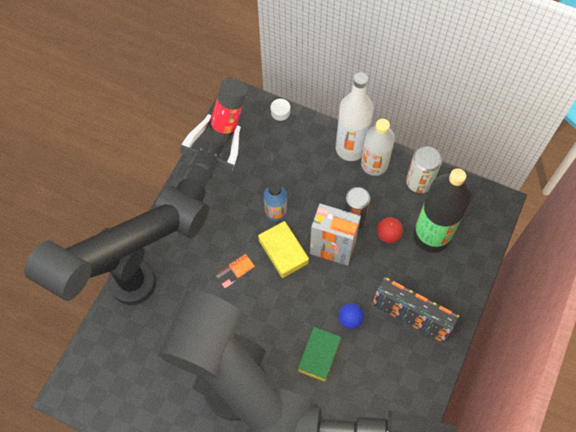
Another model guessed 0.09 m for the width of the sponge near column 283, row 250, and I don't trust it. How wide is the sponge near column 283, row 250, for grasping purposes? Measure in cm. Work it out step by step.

Distance ≈ 172.0 cm
Opposite edges: (269, 258), (297, 241)
Size in the image = √((297 − 269)² + (258 − 241)²) = 33 px
Focal length ≈ 750 px
True size = distance × size in the image / focal length = 172.0 × 33 / 750 = 7.6 cm
